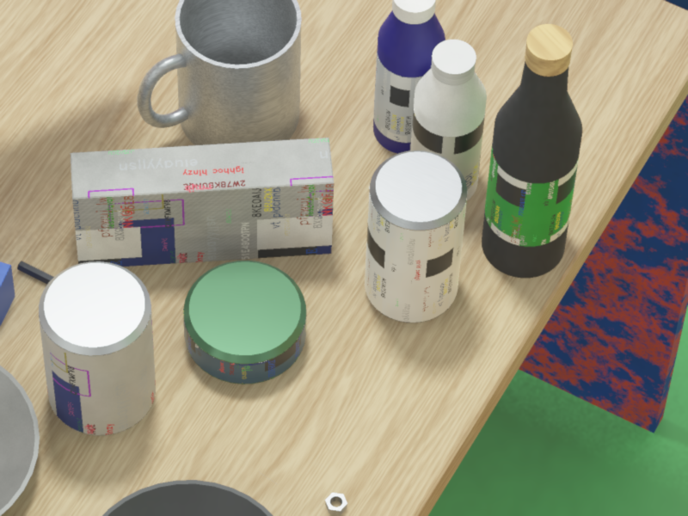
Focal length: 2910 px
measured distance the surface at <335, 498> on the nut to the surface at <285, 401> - 0.3 ft.
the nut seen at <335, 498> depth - 6.4 ft.
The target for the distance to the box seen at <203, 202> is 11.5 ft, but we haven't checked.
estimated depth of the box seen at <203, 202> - 6.6 ft.
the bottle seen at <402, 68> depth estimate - 6.7 ft.
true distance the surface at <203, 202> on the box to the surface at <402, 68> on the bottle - 0.6 ft.
